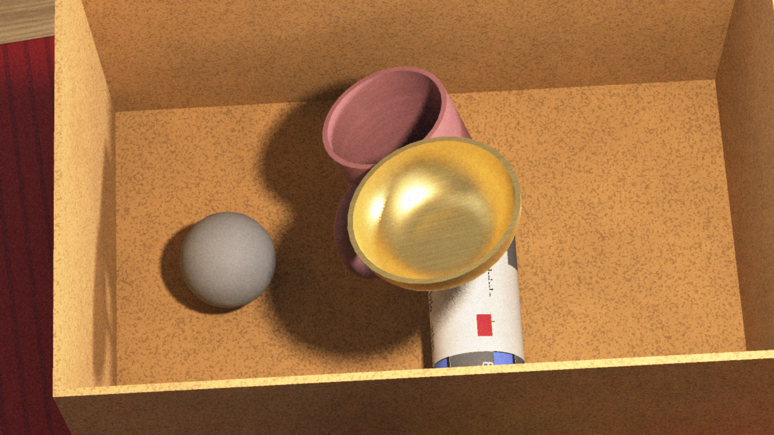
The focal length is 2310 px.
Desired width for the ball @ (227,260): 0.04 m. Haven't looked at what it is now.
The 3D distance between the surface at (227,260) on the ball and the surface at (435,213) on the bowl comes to 0.15 m.
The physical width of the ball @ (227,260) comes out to 0.06 m.
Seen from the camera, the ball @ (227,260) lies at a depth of 1.34 m.
